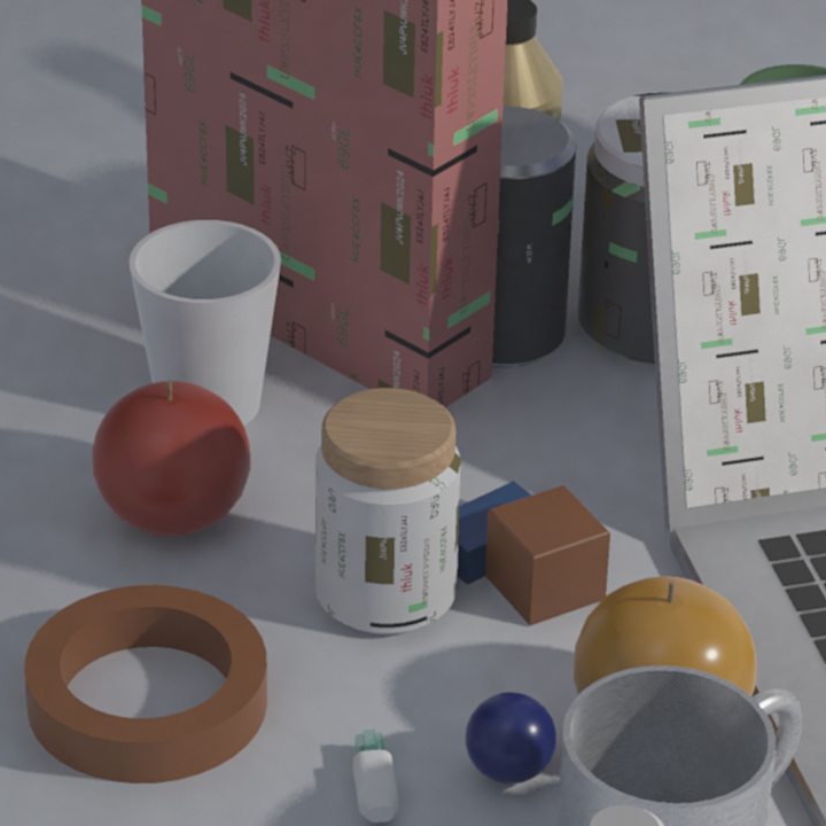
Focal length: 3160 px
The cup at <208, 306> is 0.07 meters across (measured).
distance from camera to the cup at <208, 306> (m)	1.62
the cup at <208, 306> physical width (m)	0.07
